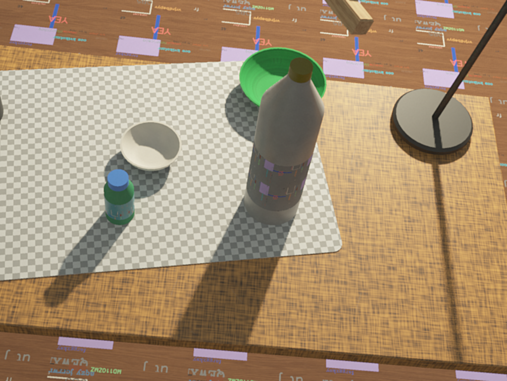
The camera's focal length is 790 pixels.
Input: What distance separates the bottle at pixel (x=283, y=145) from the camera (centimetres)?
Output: It's roughly 106.9 cm from the lens.
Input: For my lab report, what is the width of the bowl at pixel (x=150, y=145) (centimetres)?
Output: It's about 9.7 cm across.
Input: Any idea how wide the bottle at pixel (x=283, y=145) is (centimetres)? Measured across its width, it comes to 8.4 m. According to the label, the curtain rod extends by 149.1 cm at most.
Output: It looks closer to 8.4 cm, so I'd double-check that 8.4 m.
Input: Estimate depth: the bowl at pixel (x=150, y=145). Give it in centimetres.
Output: Roughly 129.1 cm from the viewpoint.
